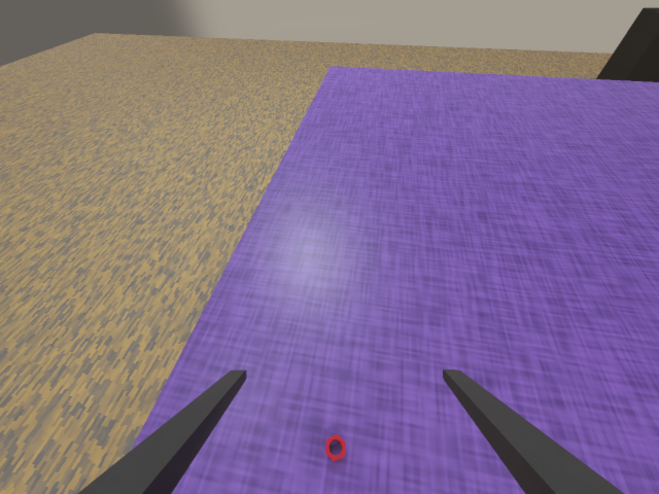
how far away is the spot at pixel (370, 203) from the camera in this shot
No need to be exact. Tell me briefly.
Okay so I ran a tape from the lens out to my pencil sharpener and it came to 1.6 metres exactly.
About 0.44 metres from the camera.

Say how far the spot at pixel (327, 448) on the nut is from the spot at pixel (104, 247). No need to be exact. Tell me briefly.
Approximately 1.63 metres.

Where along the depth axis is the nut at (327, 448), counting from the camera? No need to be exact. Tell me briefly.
The camera is 0.23 metres from the nut at (327, 448).

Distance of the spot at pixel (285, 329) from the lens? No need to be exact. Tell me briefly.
I'd say 0.3 metres.

